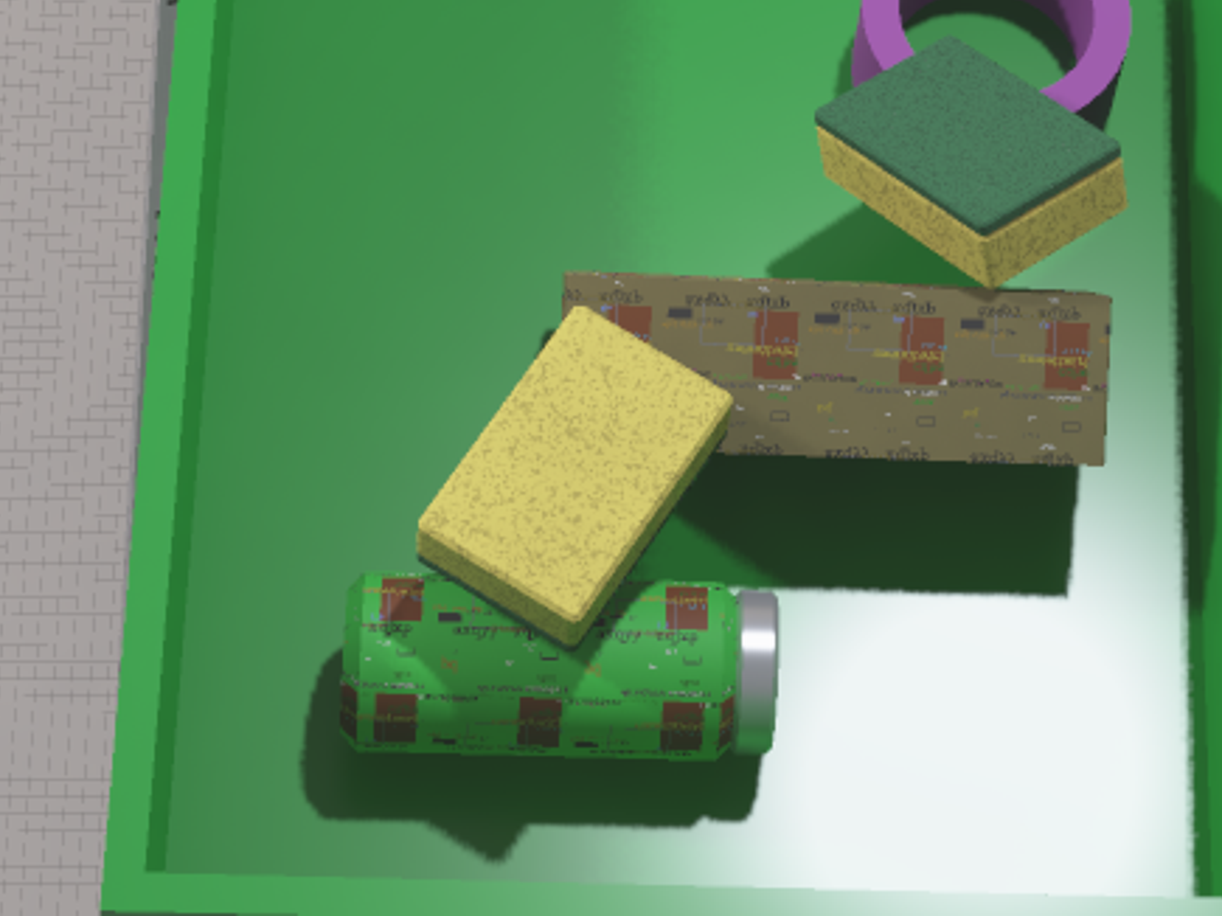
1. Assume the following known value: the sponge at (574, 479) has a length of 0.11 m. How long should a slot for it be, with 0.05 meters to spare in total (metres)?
0.16 meters
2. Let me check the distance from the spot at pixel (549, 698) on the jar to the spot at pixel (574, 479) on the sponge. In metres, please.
0.08 meters
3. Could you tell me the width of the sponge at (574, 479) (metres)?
0.07 meters
